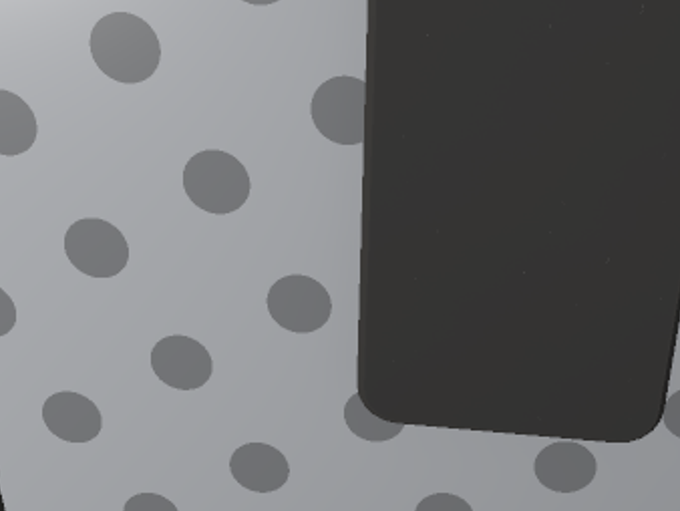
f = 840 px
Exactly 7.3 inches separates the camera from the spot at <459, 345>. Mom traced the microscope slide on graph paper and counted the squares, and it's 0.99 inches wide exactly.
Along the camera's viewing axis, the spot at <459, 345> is 7.3 inches out.
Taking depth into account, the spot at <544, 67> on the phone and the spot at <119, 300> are 4.4 inches apart.
